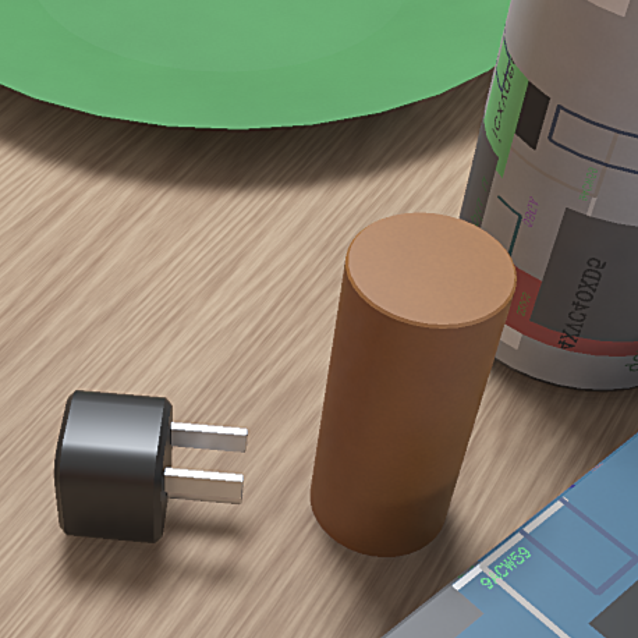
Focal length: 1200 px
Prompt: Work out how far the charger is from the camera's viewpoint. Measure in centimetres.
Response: 25

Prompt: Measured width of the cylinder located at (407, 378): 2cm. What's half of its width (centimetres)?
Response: 1

